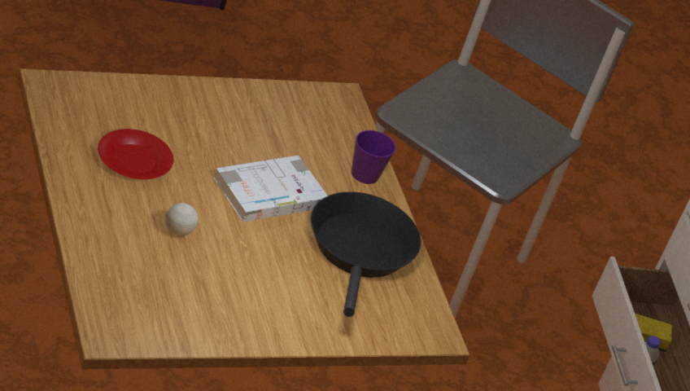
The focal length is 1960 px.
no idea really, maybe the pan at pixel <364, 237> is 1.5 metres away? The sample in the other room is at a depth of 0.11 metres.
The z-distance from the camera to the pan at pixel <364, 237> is 4.15 metres.
